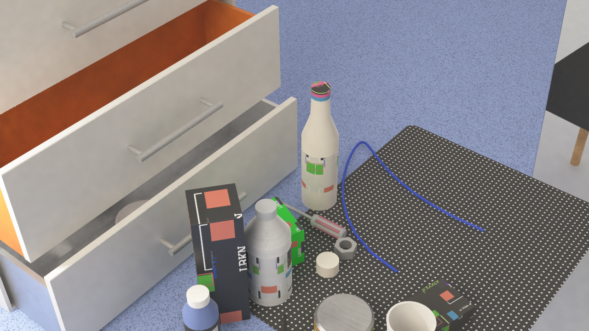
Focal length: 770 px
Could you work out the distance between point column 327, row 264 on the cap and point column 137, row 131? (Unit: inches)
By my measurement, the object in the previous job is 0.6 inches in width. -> about 13.9 inches
